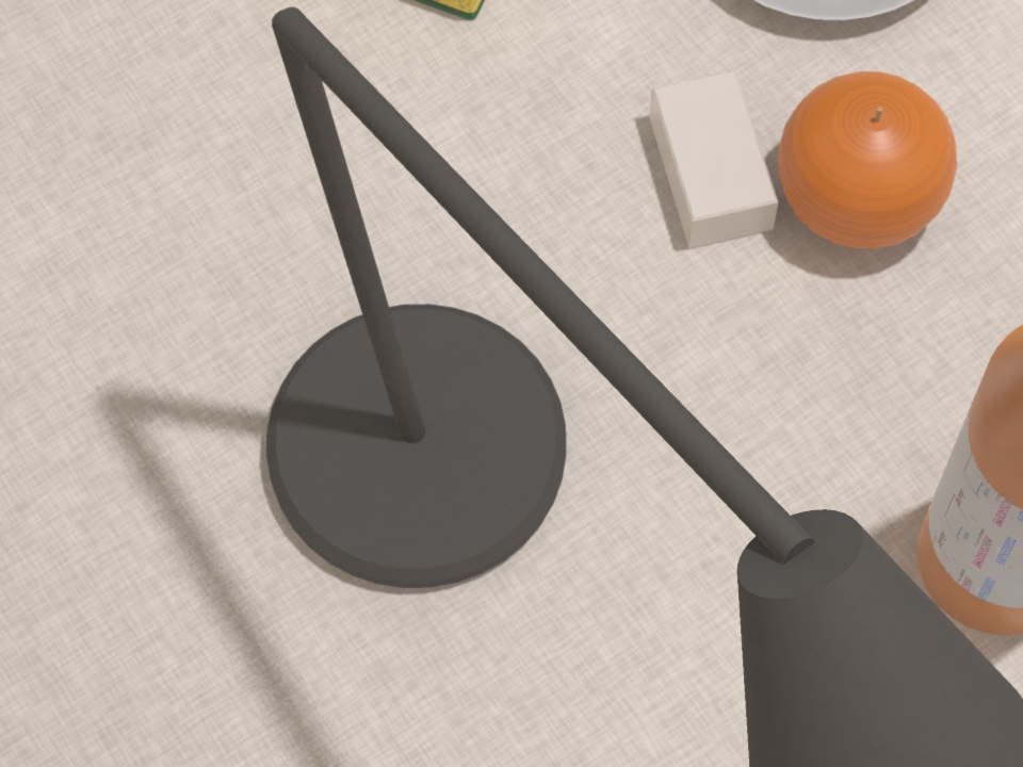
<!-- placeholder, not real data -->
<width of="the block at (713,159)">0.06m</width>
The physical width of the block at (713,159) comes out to 0.05m.
